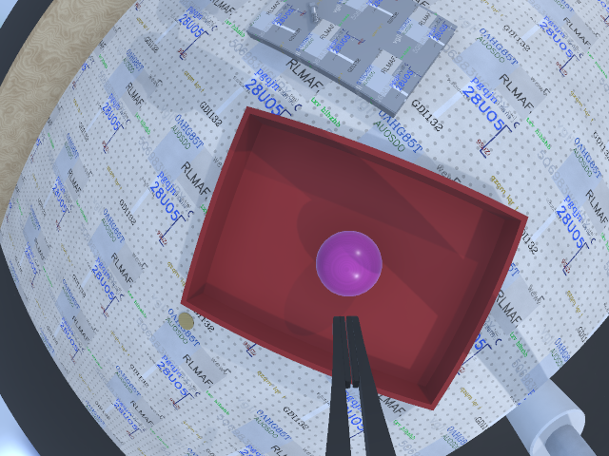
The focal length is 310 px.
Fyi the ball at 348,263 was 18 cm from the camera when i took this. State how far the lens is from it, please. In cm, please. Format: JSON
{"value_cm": 18}
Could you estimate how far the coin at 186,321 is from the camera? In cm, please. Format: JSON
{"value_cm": 25.6}
